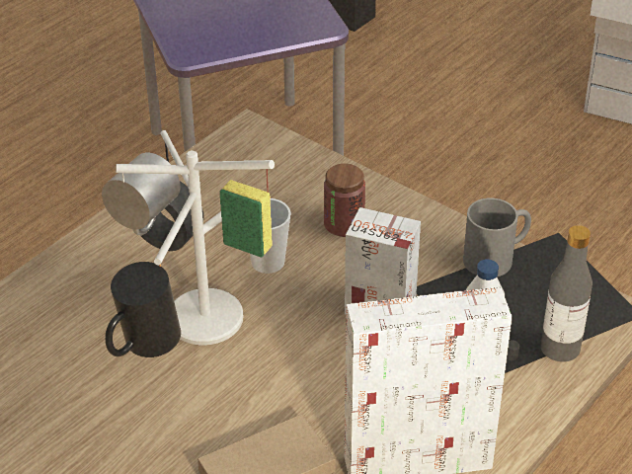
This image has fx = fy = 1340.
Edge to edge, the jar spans 7cm.
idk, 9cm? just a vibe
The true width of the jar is 7cm.
